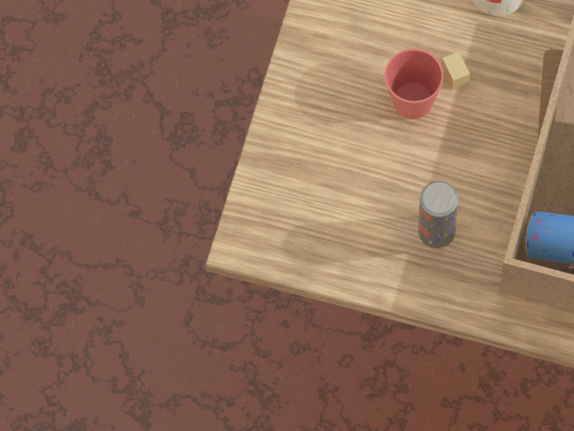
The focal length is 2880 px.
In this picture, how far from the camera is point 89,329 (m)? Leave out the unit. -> 4.81
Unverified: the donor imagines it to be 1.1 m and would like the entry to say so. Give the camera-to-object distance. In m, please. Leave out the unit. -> 4.81
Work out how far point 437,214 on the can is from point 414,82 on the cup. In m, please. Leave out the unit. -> 0.28
